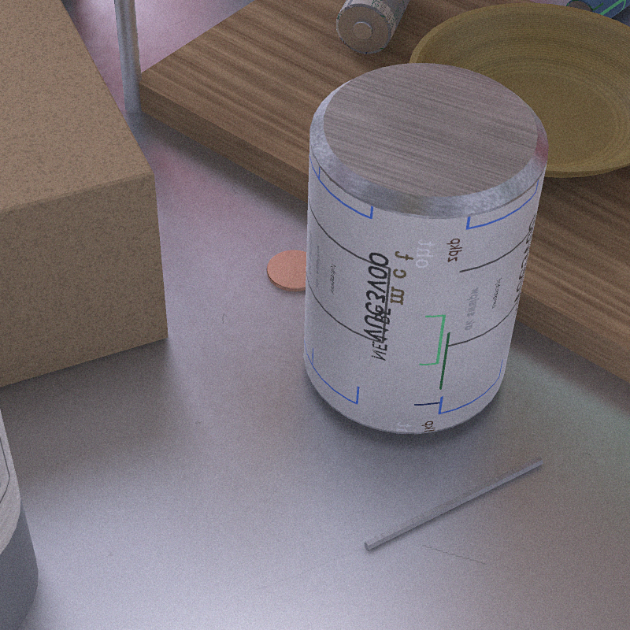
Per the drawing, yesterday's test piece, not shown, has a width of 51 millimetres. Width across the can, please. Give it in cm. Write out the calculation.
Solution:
Distance from the camera ≈ 40.8 cm
Edges: (307, 245), (528, 251)
Size in pixels = sqrt((528 - 307)^2 + (251 - 245)^2) = 221 px
Focal length ≈ 1280 px
True size = distance from the camera * size in pixels / focal length = 40.8 * 221 / 1280 = 7.0 cm
